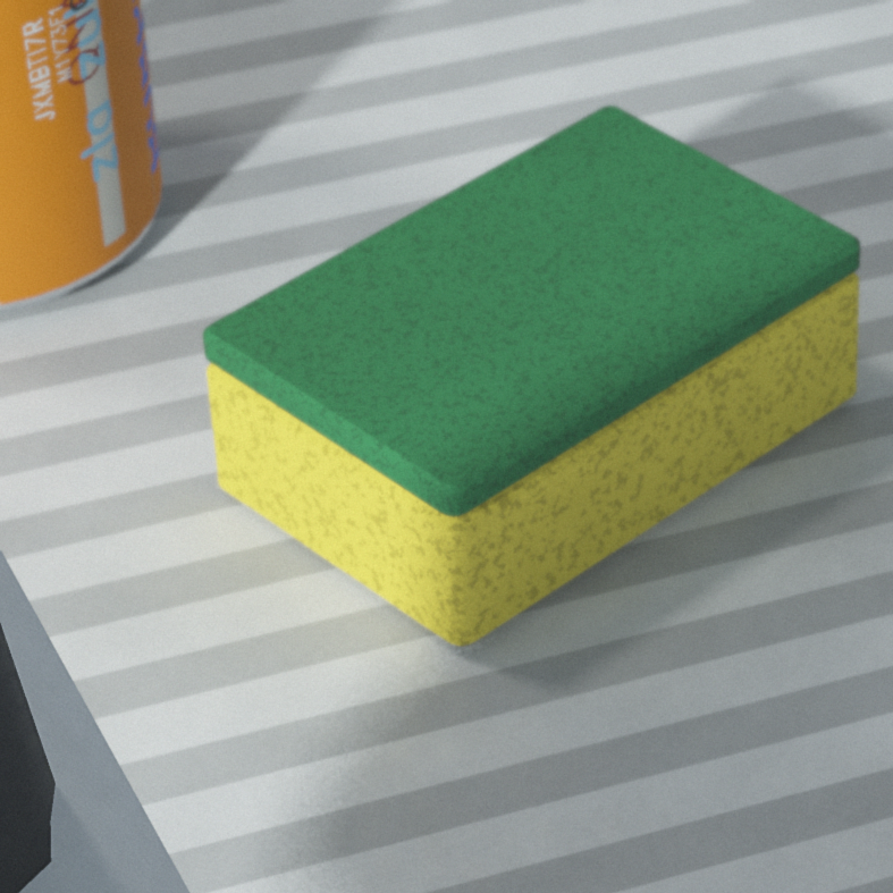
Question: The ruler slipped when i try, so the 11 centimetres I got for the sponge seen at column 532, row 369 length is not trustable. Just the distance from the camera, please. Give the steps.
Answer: Actual size ≈ 9.6 cm
Edges: (277, 524), (783, 197)
Apparent size = √((783 − 277)² + (524 − 197)²) = 602 px
Focal length ≈ 3730 px
Depth = focal length × actual size / apparent size = 3730 × 9.6 / 602 = 59.5 cm
